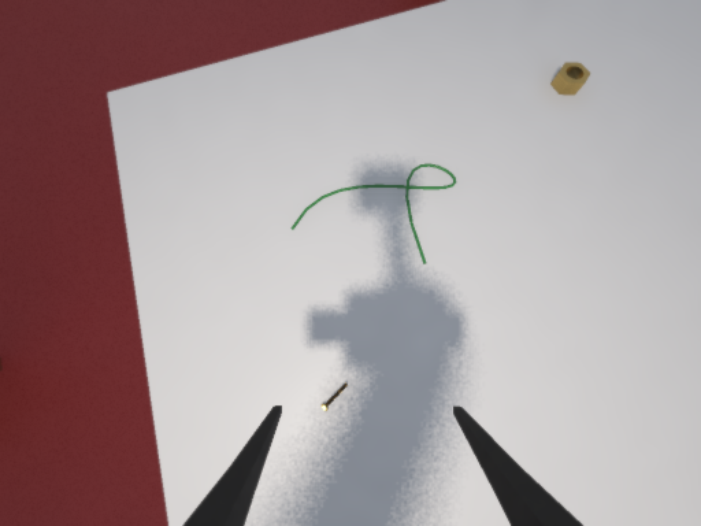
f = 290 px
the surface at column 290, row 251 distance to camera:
302 mm
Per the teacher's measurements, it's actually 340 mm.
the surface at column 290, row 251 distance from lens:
340 mm
